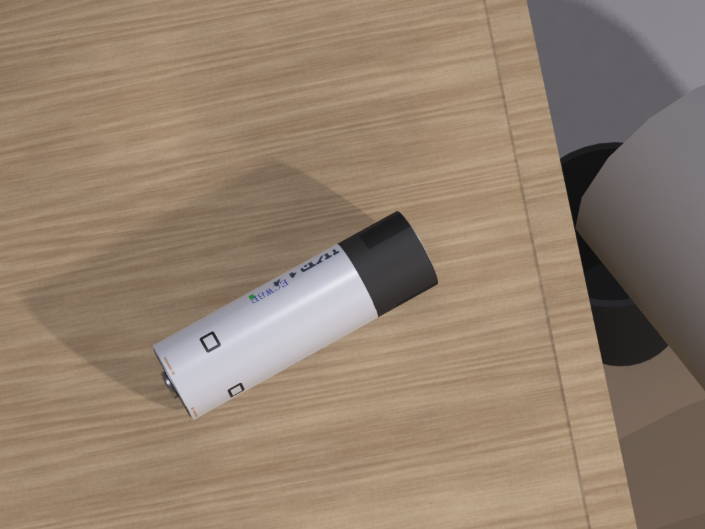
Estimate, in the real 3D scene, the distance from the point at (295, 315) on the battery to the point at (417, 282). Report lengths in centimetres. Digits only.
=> 3.1
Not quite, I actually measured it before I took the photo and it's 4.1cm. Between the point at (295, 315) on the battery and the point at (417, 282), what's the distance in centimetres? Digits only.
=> 4.1
